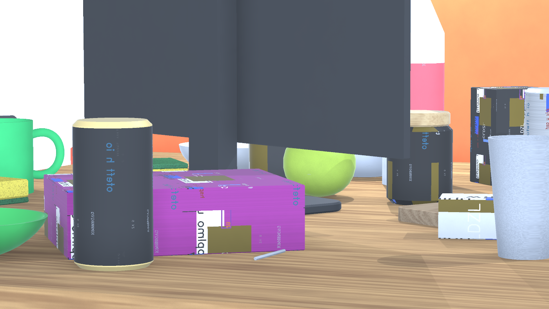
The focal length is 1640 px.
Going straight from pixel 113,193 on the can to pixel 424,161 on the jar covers 0.54 m.
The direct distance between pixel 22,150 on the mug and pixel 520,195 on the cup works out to 0.73 m.
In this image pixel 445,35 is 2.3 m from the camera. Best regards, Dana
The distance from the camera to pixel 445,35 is 2.3 m.
